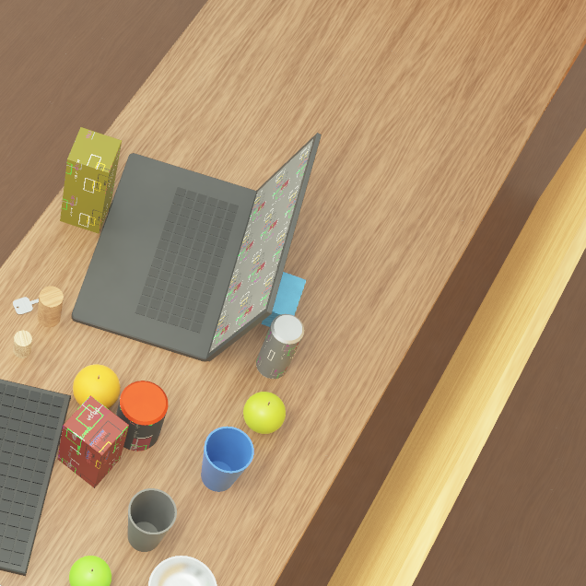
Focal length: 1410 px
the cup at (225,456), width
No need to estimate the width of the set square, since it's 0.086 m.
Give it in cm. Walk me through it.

Depth ≈ 214.7 cm
Opposite edges: (203, 480), (243, 432)
Apparent size = √((243 - 203)² + (480 - 432)²) = 62 px
True size = depth × apparent size / focal length = 214.7 × 62 / 1410 = 9.4 cm
